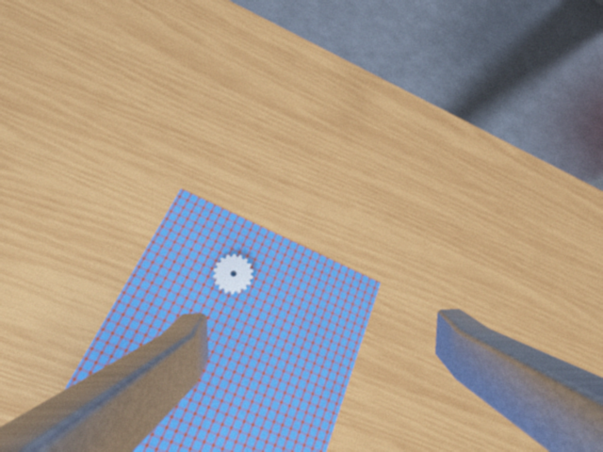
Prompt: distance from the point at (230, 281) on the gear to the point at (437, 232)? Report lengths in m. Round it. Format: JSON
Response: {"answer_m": 0.28}

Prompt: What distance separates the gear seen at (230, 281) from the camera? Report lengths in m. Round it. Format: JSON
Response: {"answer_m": 0.38}

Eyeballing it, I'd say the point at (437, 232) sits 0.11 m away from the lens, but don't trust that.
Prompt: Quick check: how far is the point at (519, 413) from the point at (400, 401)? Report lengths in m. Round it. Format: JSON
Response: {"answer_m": 0.36}

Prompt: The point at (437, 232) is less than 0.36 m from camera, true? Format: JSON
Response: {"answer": false}

